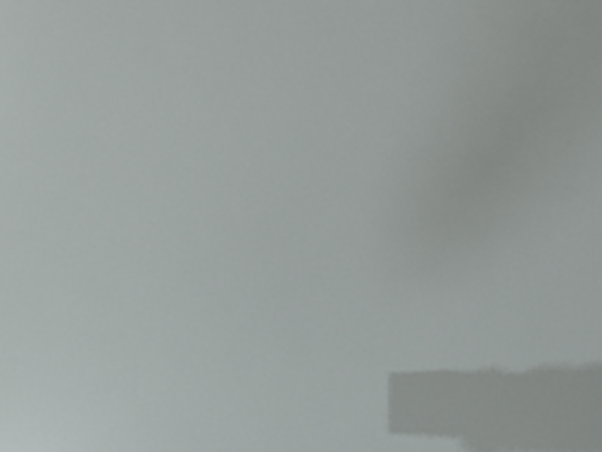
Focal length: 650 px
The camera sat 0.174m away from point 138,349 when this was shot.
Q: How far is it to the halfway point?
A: 0.087m
